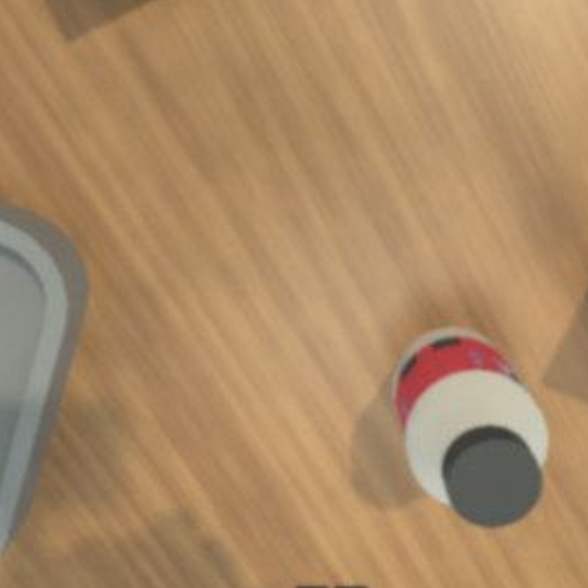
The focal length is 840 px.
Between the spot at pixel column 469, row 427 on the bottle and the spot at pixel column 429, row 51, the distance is 14.6 centimetres.
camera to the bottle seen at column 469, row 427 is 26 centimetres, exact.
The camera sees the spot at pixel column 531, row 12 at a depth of 31.7 centimetres.
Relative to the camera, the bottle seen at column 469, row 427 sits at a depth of 26 centimetres.
